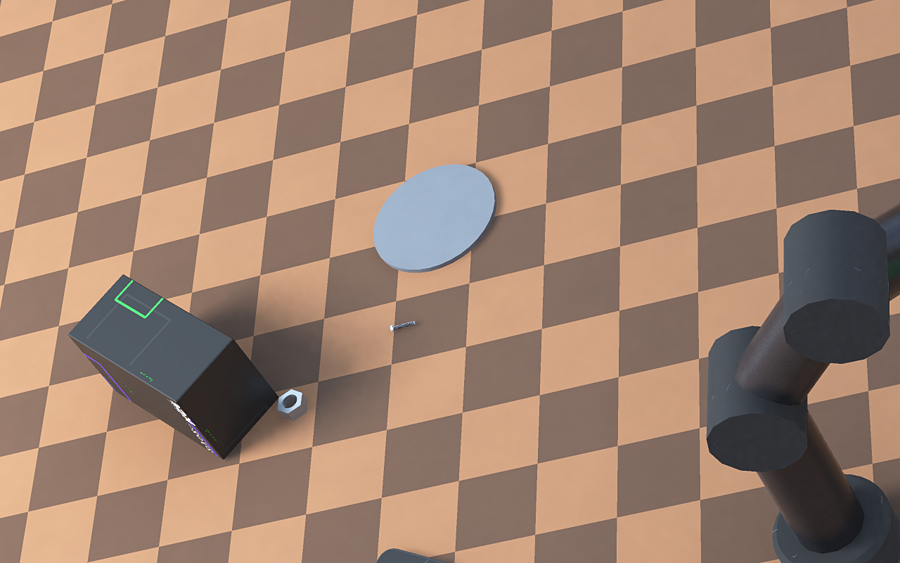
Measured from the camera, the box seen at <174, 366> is 215 cm away.
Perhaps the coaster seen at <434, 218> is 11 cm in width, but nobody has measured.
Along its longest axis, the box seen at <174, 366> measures 16 cm.
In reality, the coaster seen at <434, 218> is 10 cm wide.
